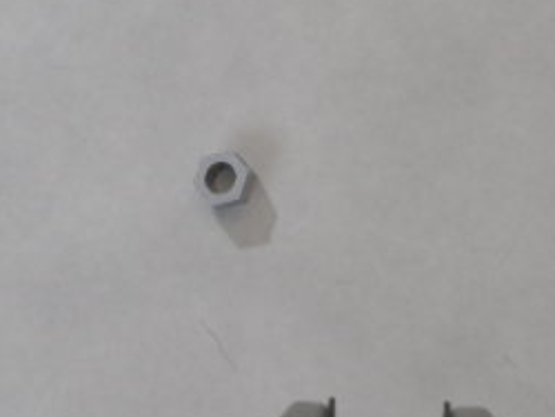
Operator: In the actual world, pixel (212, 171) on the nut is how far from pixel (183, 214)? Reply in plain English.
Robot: Around 0.8 inches.
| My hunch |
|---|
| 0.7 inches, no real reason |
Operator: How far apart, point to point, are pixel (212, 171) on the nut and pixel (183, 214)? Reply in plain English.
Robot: I'd say 0.8 inches.
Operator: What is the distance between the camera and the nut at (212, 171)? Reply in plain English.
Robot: 11.8 inches from the camera.
